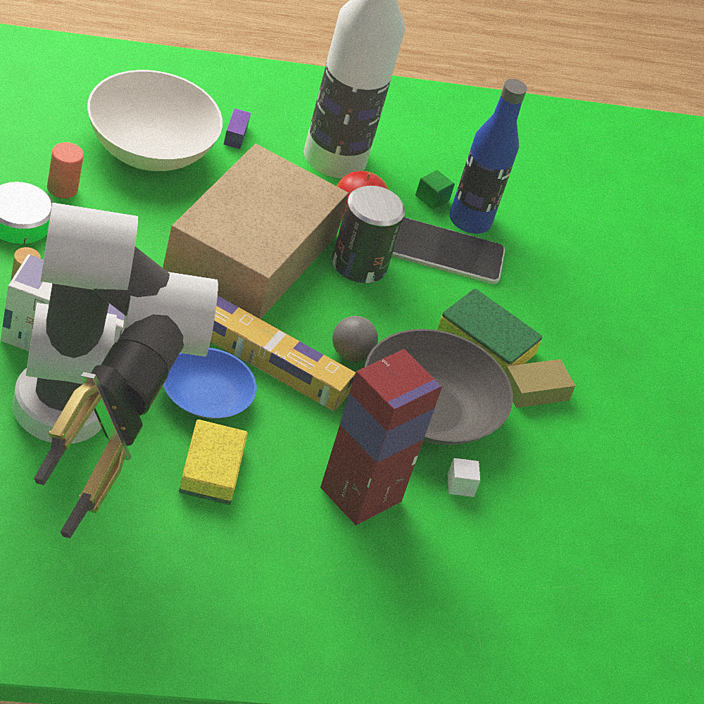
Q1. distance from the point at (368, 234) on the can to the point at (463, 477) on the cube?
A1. 36 centimetres

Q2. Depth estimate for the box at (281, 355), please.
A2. 263 centimetres

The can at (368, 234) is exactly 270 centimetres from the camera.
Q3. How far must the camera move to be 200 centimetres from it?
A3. 70 centimetres

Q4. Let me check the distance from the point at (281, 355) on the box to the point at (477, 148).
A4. 41 centimetres

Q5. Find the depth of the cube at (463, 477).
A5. 253 centimetres

